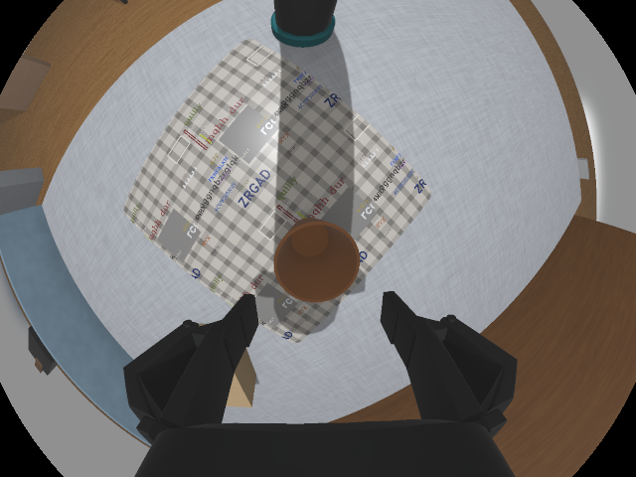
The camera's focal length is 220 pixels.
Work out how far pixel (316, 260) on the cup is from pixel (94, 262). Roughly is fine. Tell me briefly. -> ~17 inches
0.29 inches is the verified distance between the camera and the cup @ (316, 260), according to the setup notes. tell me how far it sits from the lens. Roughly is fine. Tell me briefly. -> I think there's been a mix-up: it looks like 11 inches, not 0.29 inches.
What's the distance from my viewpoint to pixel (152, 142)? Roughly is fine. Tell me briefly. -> Its depth is about 9 inches.
